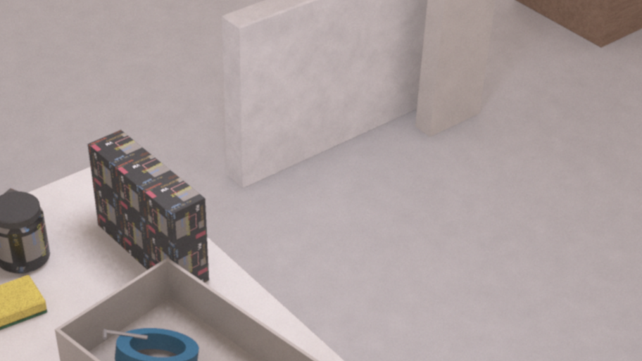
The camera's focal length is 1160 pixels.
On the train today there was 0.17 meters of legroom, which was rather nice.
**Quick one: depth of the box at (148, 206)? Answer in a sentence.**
It's 1.65 meters away.

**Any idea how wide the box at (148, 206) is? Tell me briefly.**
Roughly 0.23 meters.

